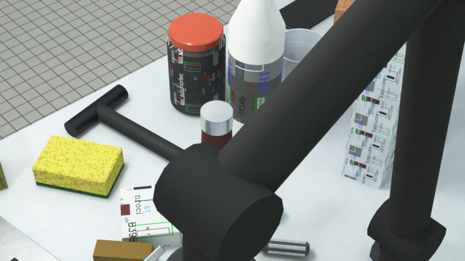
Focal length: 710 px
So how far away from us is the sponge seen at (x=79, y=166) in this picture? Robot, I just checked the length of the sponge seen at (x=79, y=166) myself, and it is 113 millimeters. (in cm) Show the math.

Actual span = 11.3 cm (given)
Endpoints: (38, 158), (119, 174)
Span in the image = √((119 − 38)² + (174 − 158)²) = 83 px
Depth = focal length × actual span / span in the image = 710 × 11.3 / 83 = 96.7 cm
